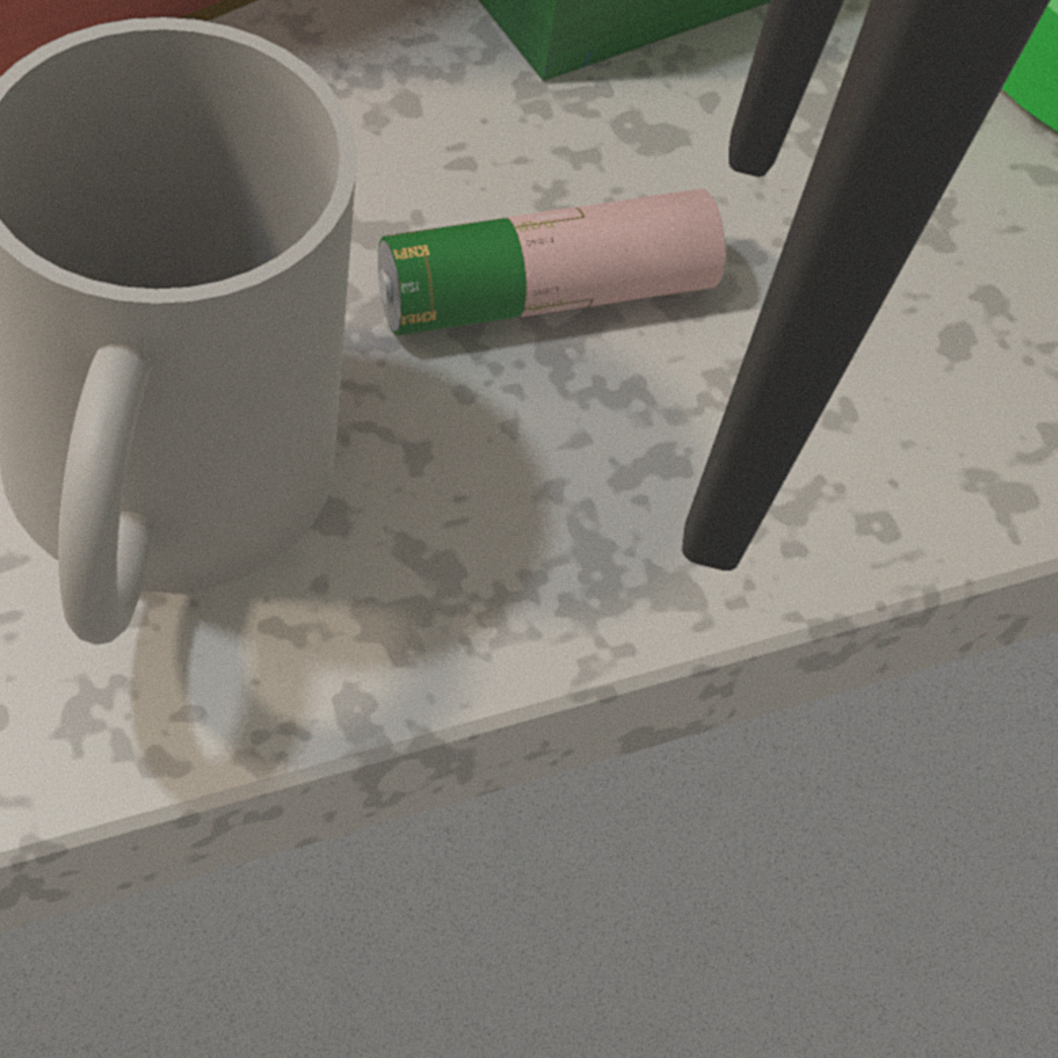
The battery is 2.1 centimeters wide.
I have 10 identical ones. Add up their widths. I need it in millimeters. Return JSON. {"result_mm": 210}
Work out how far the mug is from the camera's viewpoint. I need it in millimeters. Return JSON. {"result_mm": 402}
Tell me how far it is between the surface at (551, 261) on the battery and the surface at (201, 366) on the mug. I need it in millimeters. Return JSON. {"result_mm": 114}
